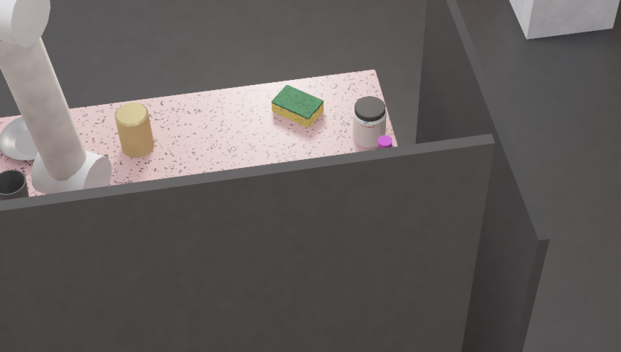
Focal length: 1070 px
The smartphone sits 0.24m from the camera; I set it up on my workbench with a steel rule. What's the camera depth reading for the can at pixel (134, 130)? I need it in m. 2.34m.
